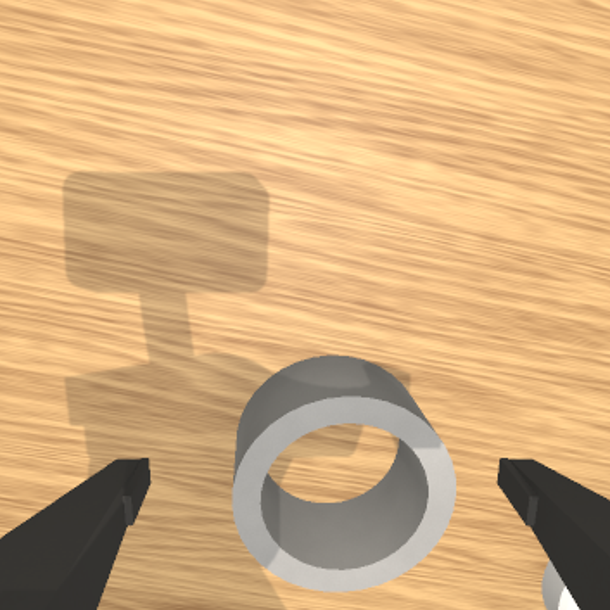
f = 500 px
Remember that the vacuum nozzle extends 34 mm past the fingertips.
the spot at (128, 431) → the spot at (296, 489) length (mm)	97
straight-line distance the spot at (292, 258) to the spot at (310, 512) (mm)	138
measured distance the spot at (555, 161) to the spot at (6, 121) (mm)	255
